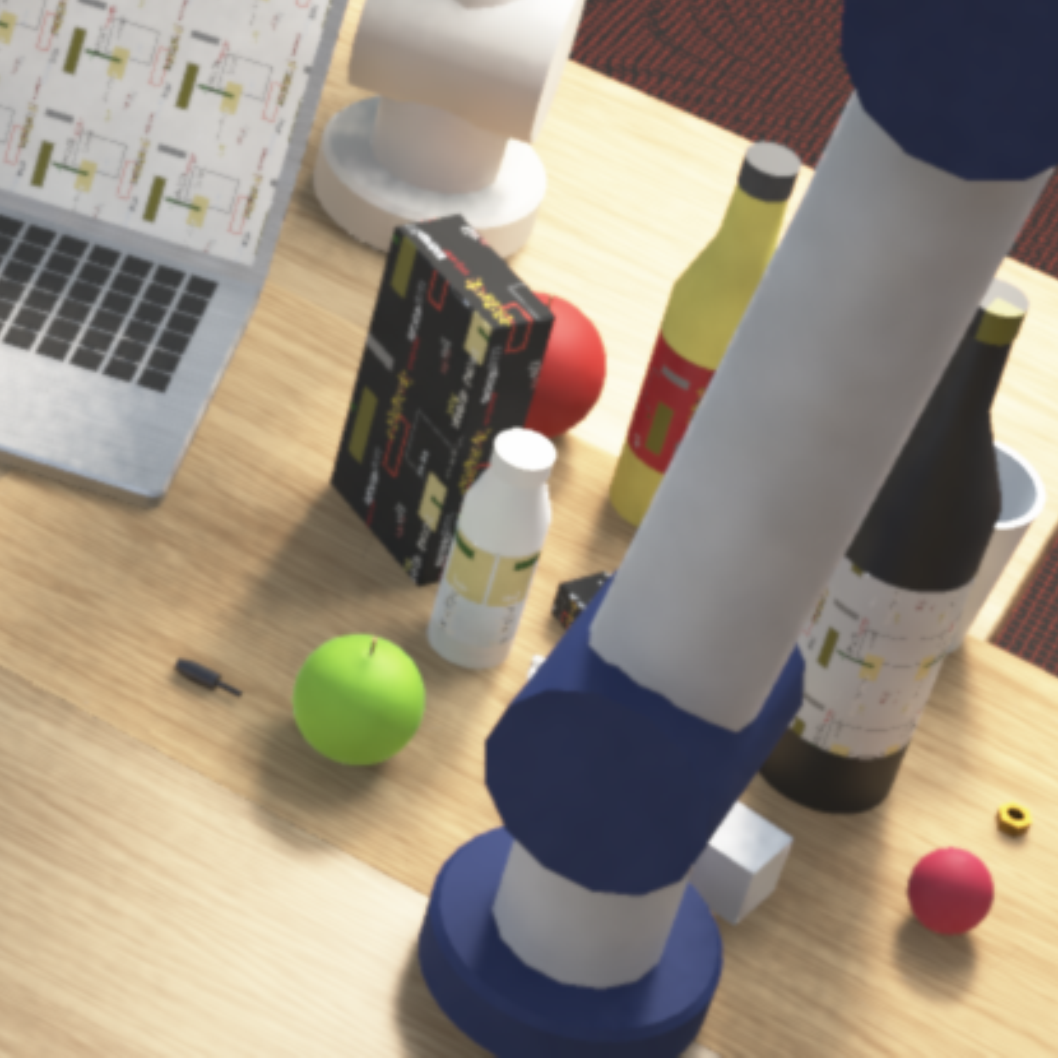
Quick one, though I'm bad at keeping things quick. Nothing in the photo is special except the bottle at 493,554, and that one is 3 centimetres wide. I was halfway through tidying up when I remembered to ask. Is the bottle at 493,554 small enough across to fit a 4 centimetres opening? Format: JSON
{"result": true}

